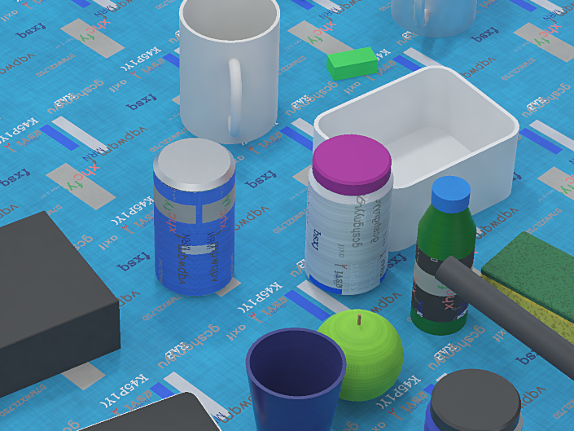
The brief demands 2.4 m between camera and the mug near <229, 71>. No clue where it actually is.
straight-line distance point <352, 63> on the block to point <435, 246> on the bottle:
0.35 m
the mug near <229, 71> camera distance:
1.89 m
